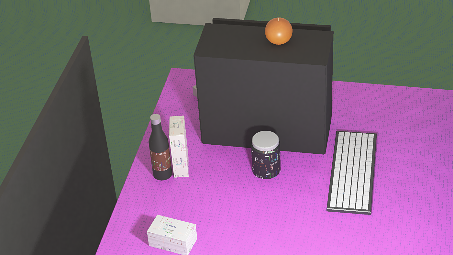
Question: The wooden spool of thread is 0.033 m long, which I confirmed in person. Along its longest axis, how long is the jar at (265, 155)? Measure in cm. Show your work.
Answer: Distance from the camera ≈ 292.0 cm
Opposite edges: (265, 130), (266, 179)
Apparent span = √((266 − 265)² + (179 − 130)²) = 49 px
Focal length ≈ 950 px
True span = distance from the camera × apparent span / focal length = 292.0 × 49 / 950 = 15.1 cm
